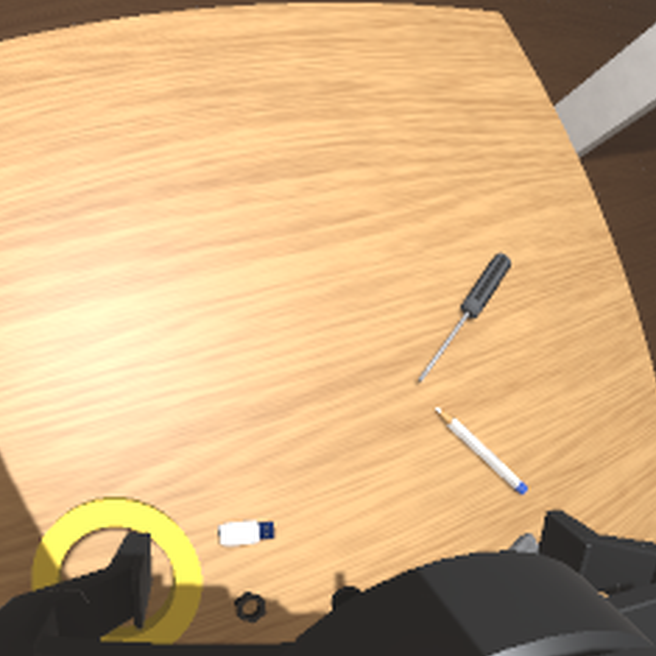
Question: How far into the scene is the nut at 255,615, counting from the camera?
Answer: 34.5 cm

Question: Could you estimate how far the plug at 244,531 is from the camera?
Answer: 35.3 cm

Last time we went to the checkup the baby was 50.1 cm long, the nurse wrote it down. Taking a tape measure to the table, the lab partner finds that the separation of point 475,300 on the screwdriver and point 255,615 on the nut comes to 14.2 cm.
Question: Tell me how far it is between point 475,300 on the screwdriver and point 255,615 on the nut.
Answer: 14.2 cm

